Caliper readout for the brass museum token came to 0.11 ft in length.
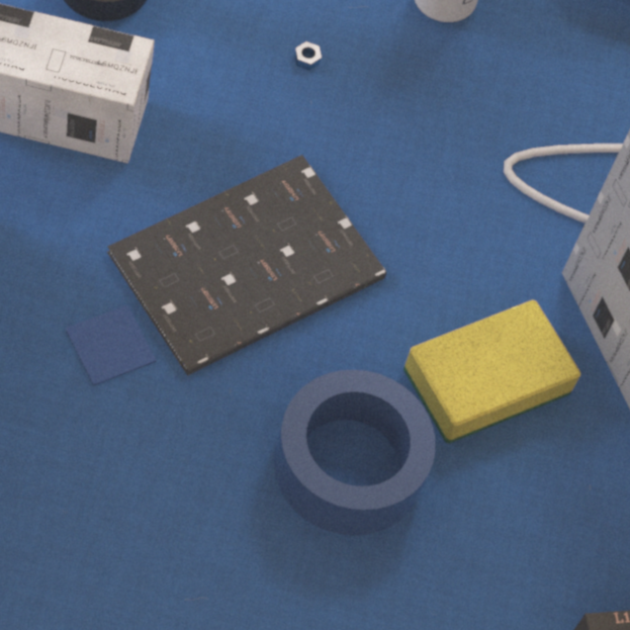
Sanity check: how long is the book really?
0.6 ft

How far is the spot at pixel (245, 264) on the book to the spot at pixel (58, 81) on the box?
0.7 ft

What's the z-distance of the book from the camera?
5.4 ft

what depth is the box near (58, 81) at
5.4 ft

